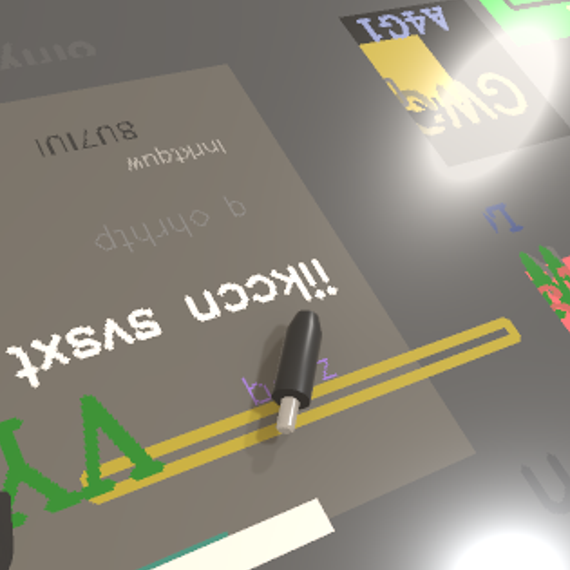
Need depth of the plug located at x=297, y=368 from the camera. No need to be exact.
25 cm
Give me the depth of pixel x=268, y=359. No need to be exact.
26 cm
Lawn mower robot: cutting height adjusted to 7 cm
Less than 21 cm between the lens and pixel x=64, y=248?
no
